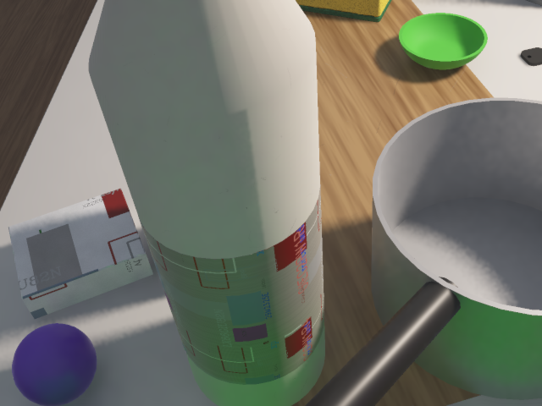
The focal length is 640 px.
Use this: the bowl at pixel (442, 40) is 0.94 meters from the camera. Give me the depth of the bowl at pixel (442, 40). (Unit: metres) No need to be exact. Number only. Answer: 0.94
